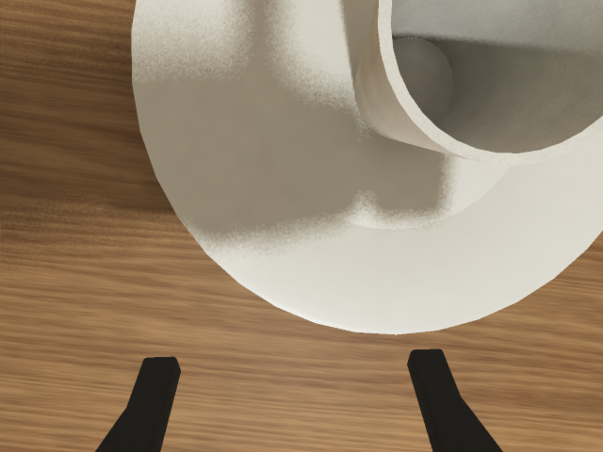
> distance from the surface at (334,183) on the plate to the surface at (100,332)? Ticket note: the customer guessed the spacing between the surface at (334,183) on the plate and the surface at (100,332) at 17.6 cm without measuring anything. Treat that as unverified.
about 14.4 cm
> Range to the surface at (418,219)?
about 18 cm
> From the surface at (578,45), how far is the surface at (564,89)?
about 1.2 cm
